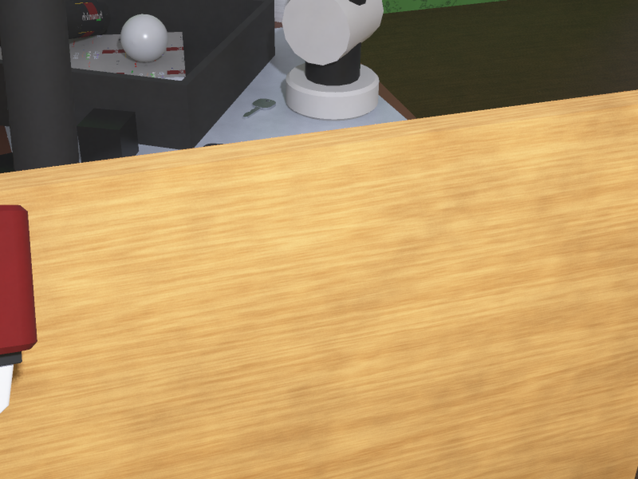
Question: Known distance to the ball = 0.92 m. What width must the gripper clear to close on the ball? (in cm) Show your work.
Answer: Depth ≈ 92.0 cm, as given
Opposite edges: (120, 38), (167, 38)
Size in the image = 167 − 120 = 47 px
Focal length ≈ 920 px
Physical size = depth × size in the image ÷ focal length = 92.0 × 47 ÷ 920 = 4.7 cm
